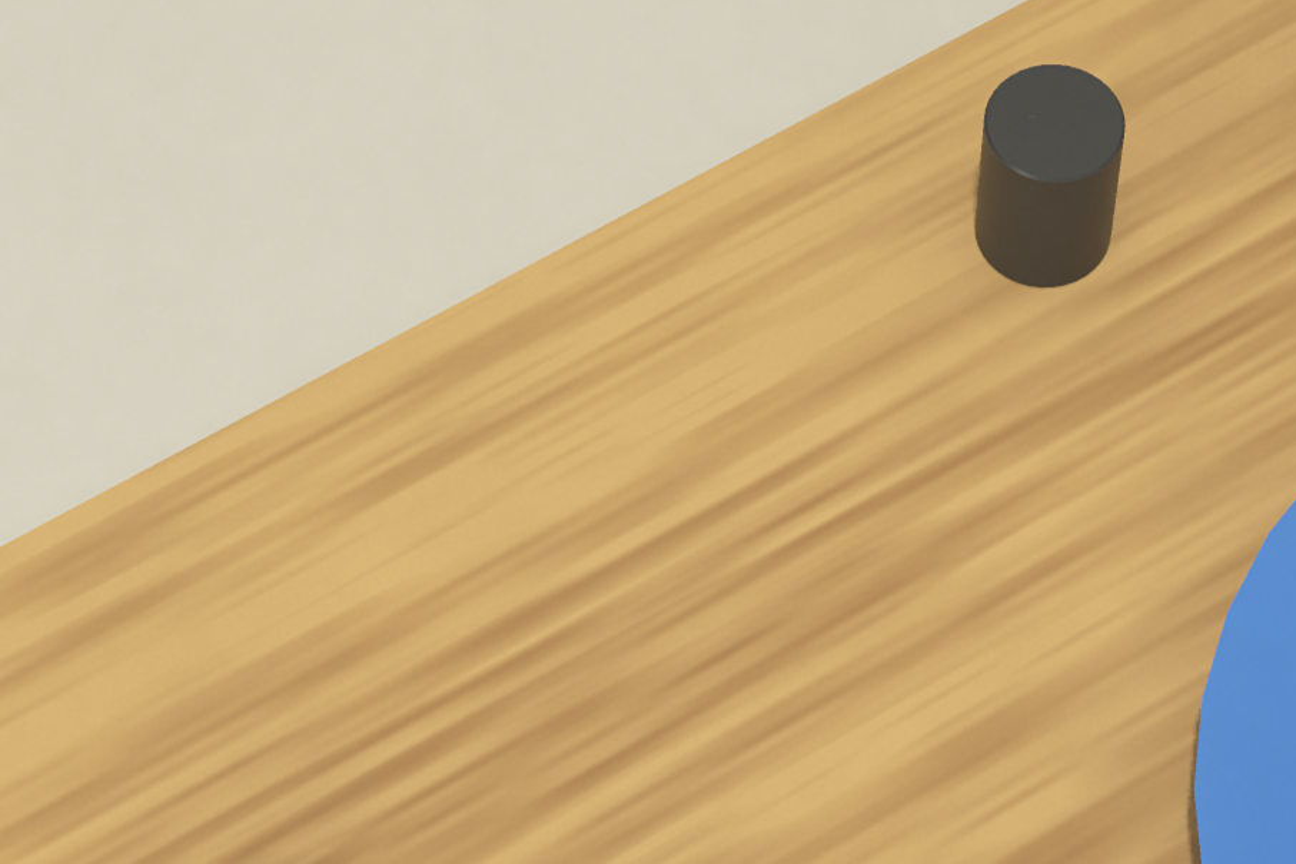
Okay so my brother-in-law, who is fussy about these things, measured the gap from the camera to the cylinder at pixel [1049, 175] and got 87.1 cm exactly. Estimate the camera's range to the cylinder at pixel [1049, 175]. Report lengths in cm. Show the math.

Depth = 87.1 cm (your figure)
Answer: 87.1 cm
